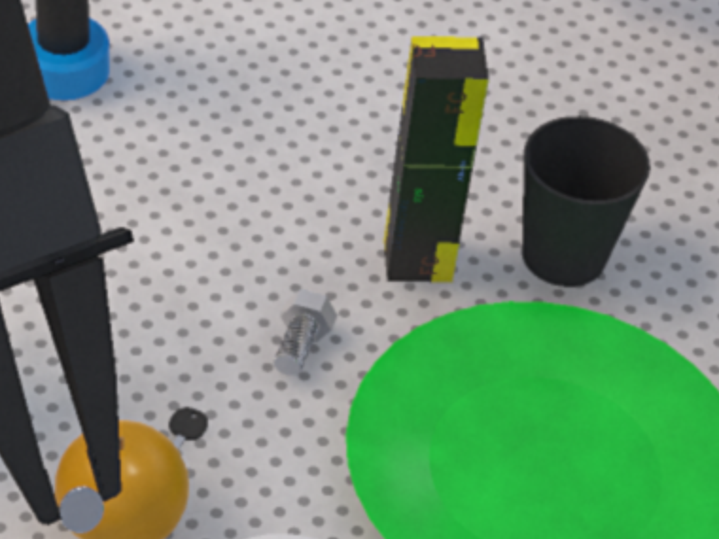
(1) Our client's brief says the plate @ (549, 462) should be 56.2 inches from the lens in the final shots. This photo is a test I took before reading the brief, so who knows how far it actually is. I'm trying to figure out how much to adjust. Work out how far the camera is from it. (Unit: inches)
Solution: 50.4
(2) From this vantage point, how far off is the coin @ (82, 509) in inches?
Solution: 32.2
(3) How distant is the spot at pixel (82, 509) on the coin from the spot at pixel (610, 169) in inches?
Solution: 25.9
